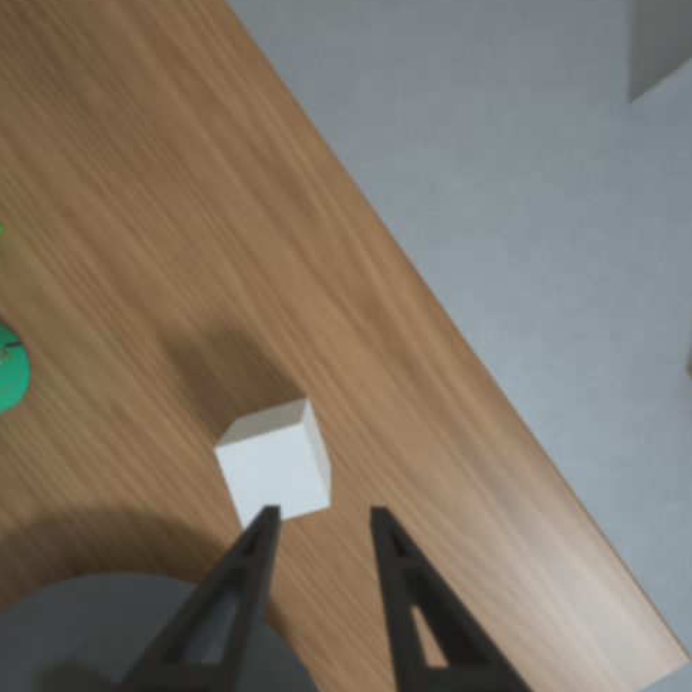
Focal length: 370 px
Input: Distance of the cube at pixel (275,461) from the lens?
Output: 16.5 centimetres
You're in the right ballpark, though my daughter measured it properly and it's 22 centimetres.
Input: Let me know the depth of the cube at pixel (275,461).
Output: 22 centimetres
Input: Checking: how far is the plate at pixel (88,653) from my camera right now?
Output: 28.8 centimetres
